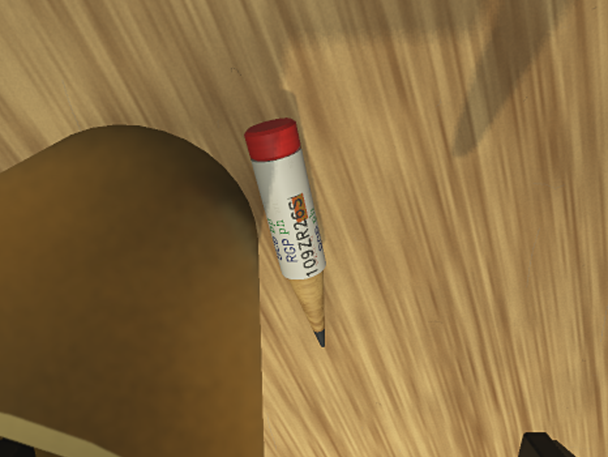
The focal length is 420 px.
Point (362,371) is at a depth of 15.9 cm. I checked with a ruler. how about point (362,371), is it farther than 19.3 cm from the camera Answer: Nope.
